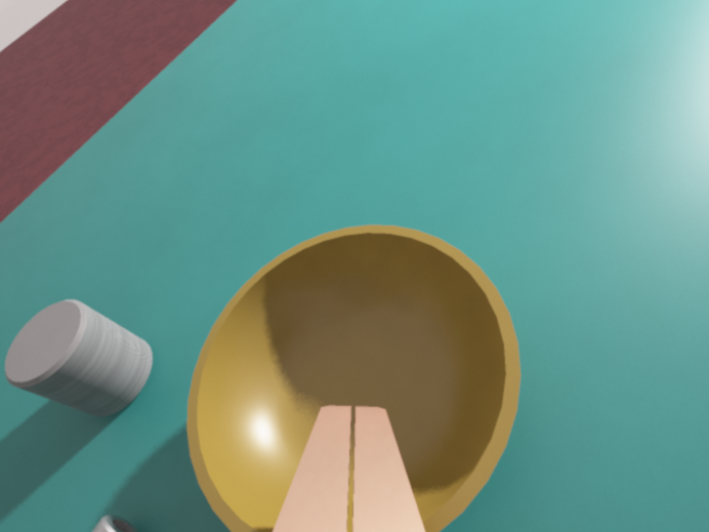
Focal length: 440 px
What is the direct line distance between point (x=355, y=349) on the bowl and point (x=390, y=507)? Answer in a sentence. Going straight from point (x=355, y=349) on the bowl to point (x=390, y=507) covers 6.9cm.
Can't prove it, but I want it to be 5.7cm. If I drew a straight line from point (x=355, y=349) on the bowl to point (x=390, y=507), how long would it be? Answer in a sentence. A straight line from point (x=355, y=349) on the bowl to point (x=390, y=507) would be 6.9cm long.
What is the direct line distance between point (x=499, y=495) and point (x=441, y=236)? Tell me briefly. Going straight from point (x=499, y=495) to point (x=441, y=236) covers 8.3cm.
